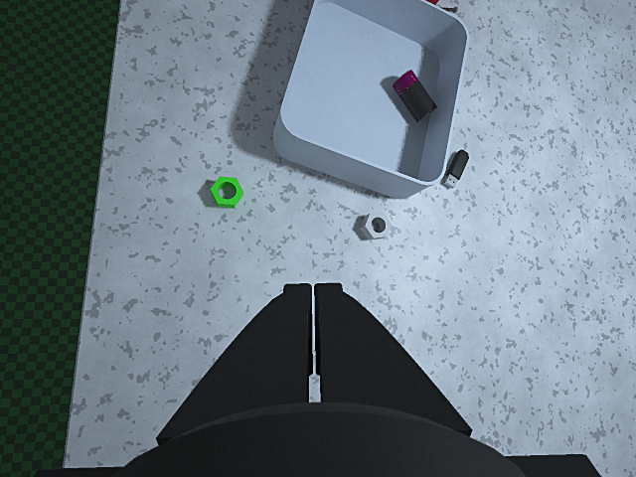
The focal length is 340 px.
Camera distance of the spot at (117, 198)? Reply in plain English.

Looks like 12 inches.

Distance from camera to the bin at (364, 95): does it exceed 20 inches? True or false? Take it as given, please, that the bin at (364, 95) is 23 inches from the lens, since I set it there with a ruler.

true

